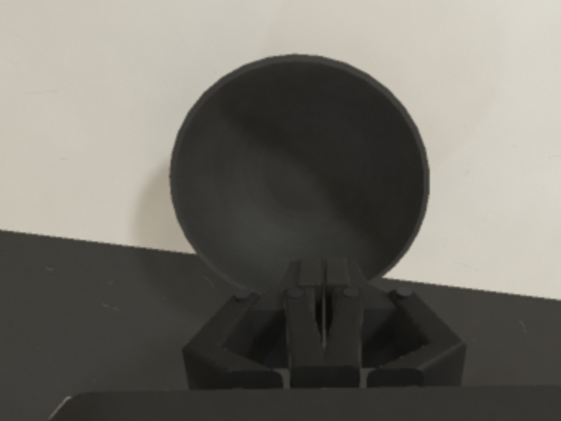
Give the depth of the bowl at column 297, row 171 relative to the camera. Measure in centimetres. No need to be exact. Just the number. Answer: 21
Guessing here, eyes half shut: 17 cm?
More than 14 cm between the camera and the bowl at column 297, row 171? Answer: Yes
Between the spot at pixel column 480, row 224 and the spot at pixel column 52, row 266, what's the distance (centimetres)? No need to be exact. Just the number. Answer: 31
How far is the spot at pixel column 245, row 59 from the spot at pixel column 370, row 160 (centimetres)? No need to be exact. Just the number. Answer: 10
